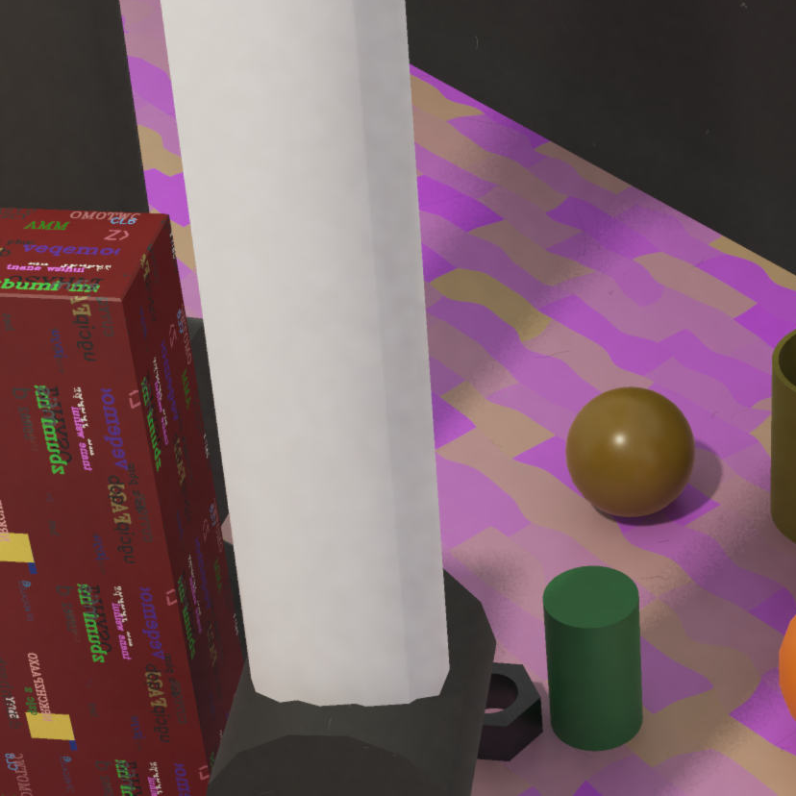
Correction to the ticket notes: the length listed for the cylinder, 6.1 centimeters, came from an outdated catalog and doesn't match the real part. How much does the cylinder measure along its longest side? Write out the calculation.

Depth: about 95.3 cm
Edges: (589, 566), (596, 750)
Apparent span = sqrt((596 - 589)^2 + (750 - 566)^2) = 184 px
Focal length: about 2280 px
Physical span = depth * apparent span / focal length = 95.3 * 184 / 2280 = 7.7 cm
